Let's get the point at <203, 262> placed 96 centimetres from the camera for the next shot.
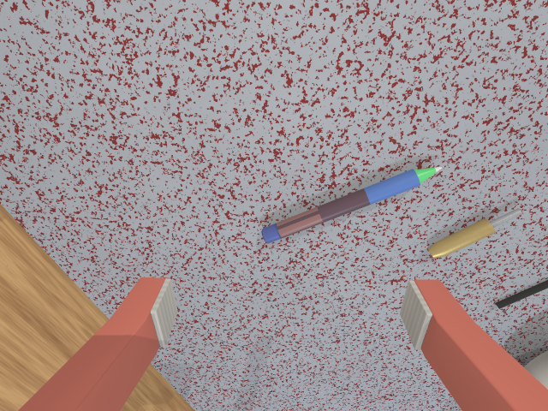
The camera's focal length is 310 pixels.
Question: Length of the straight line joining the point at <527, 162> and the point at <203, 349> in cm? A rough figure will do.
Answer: ~27 centimetres

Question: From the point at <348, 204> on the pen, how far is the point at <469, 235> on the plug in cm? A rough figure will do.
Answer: Roughly 8 centimetres in a straight line.

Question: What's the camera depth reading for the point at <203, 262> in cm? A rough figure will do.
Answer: The camera is 22 centimetres from the point at <203, 262>.

